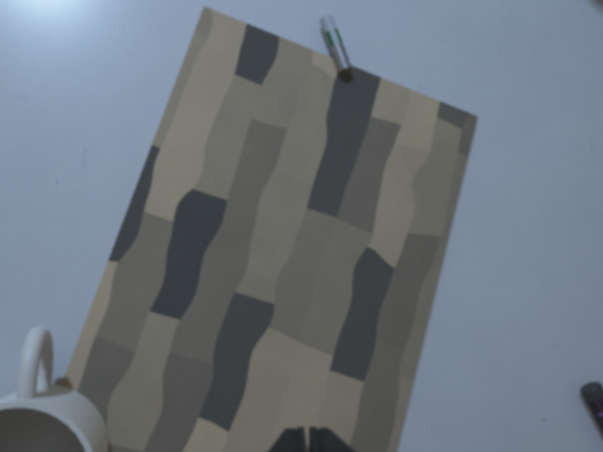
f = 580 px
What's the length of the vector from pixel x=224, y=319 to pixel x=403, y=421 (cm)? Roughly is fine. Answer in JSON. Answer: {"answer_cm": 15}
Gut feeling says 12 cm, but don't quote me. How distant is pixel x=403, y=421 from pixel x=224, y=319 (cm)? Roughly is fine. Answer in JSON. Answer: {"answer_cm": 15}
